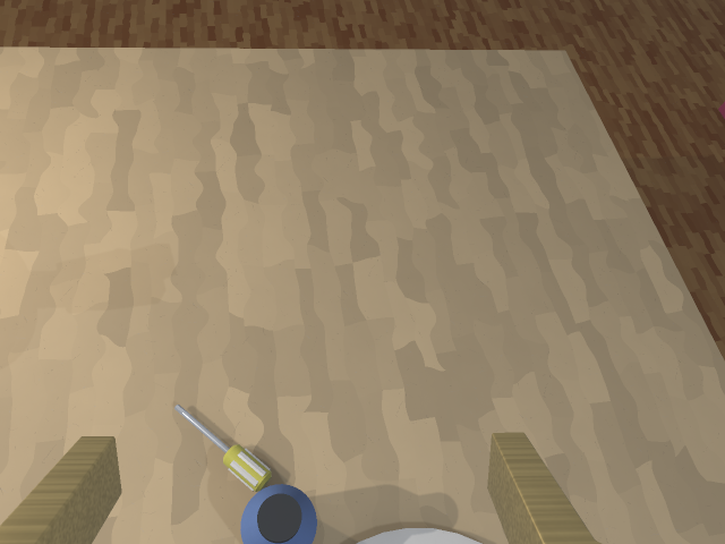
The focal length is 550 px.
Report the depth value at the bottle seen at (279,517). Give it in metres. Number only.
0.374
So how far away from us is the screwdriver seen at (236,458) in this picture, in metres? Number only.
0.492
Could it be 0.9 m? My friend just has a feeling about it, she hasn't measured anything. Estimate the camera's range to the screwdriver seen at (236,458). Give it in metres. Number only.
0.492
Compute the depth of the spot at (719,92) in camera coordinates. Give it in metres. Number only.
2.209
